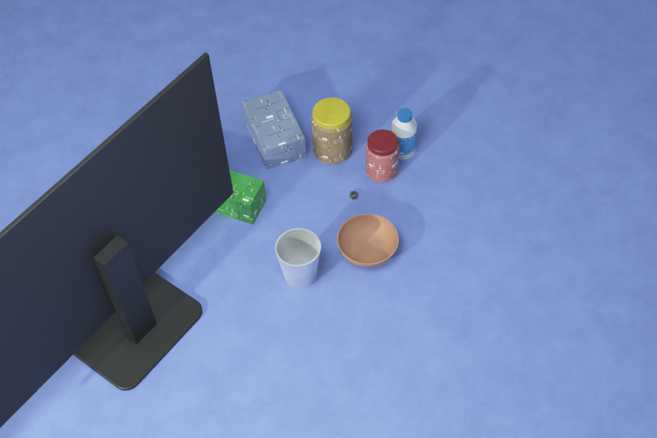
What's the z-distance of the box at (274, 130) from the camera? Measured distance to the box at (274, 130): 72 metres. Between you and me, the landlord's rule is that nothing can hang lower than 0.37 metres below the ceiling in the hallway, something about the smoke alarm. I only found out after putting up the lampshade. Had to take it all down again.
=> Roughly 1.92 metres. The 72 metres figure must have the wrong number or unit.
